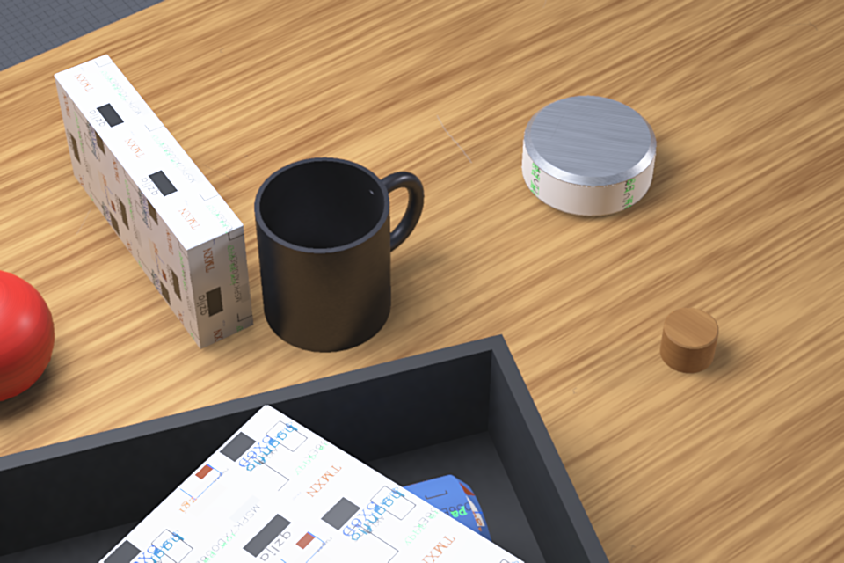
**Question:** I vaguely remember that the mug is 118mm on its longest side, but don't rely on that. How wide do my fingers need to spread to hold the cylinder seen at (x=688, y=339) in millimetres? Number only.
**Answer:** 31

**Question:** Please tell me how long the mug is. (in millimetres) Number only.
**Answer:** 115

